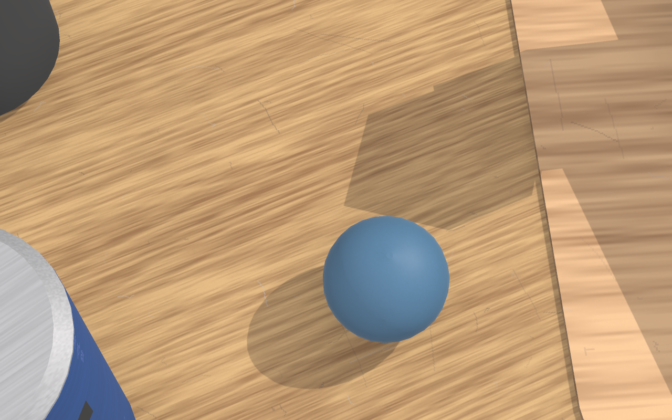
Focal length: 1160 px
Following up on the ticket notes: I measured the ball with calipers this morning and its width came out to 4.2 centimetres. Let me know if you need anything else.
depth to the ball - 37.4 centimetres.
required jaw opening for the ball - 4.2 centimetres.
